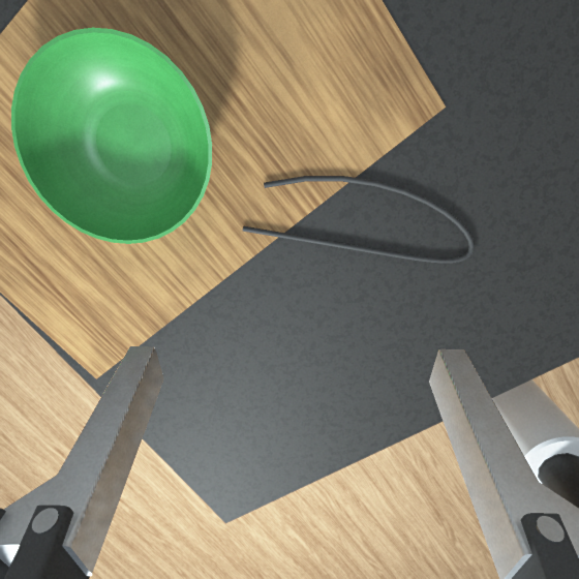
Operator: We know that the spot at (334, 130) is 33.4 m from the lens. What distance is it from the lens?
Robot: About 33.4cm, going by the photo. Is 33.4 m a typo?
